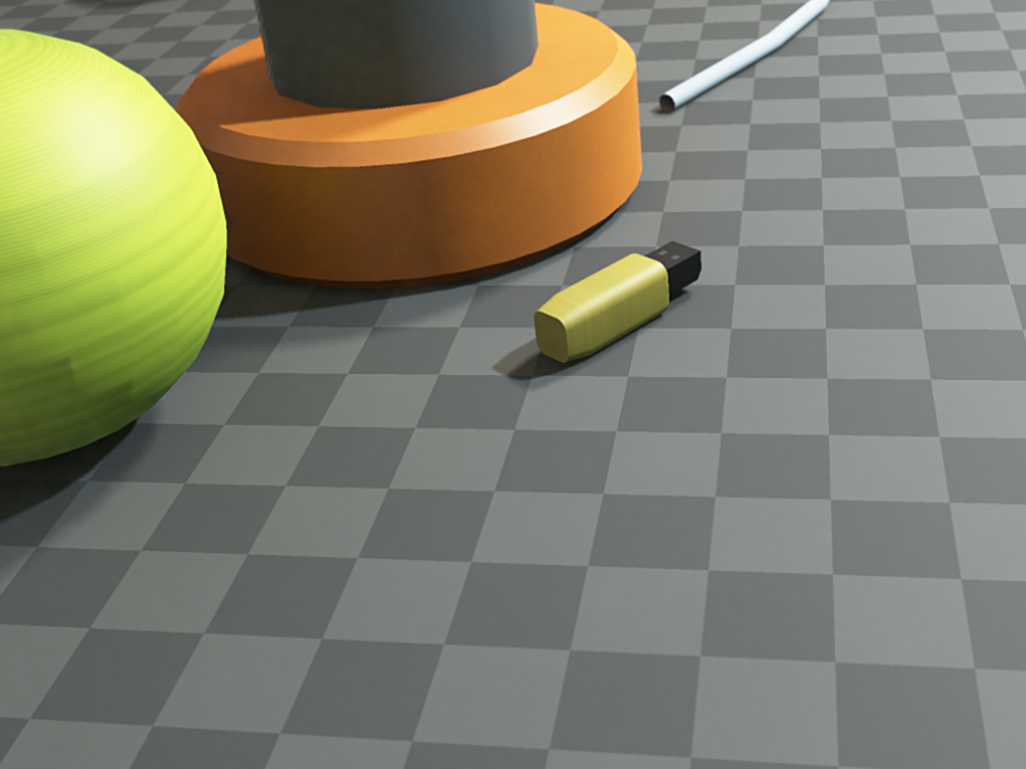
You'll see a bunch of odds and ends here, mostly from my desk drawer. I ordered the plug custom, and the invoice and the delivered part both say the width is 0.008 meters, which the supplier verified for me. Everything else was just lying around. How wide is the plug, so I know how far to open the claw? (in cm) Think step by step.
True size ≈ 0.8 cm (from the question)
Answer: 0.8 cm
